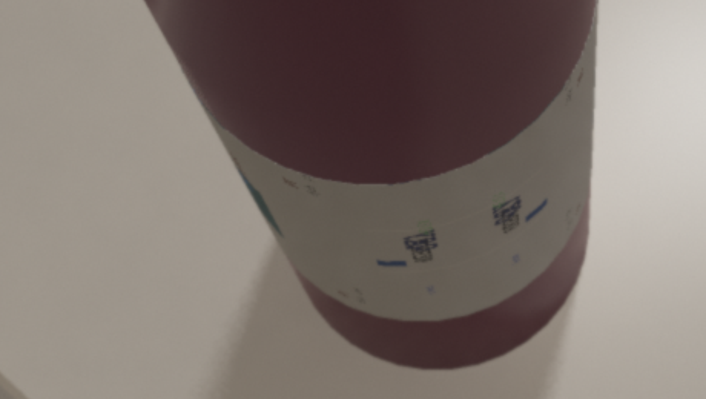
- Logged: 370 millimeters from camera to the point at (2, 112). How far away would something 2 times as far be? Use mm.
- That would be 740 millimeters.
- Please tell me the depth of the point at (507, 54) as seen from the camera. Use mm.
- The distance from the camera to the point at (507, 54) is 208 millimeters.
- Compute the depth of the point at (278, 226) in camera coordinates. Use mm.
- The distance between the lens and the point at (278, 226) is 279 millimeters.
